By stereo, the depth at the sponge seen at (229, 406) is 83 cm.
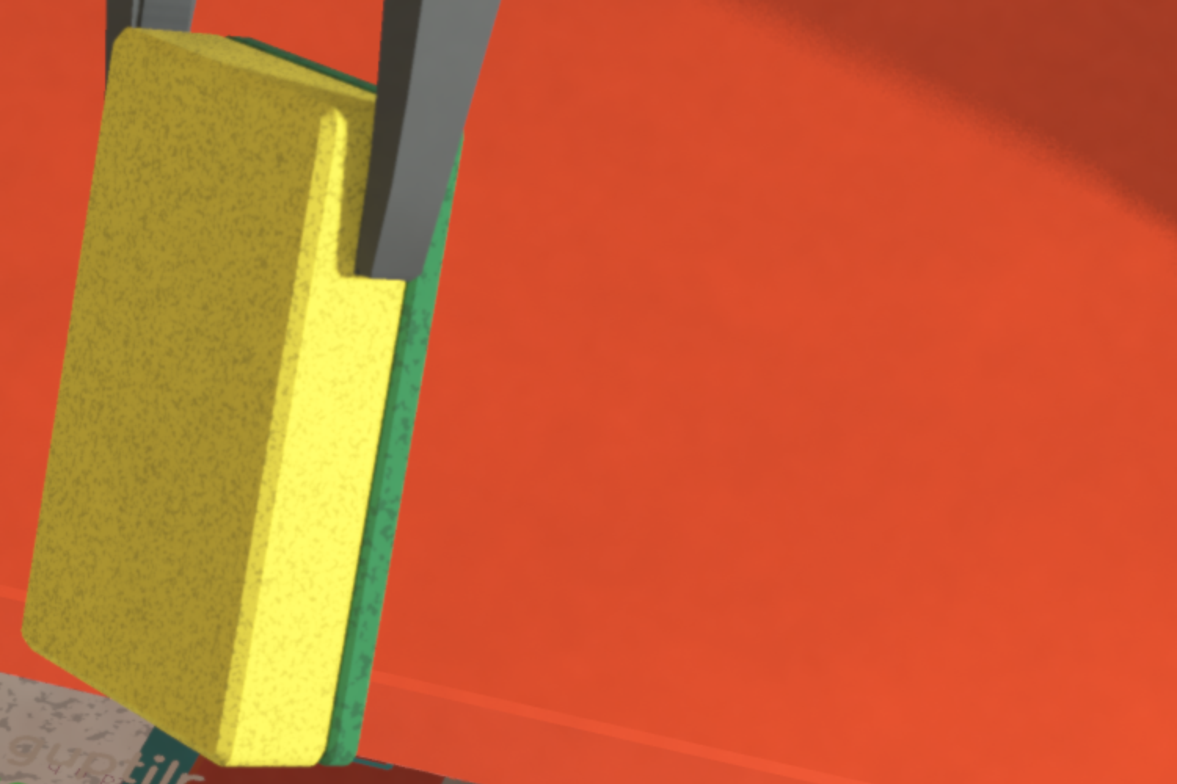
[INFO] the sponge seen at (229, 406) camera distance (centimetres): 83
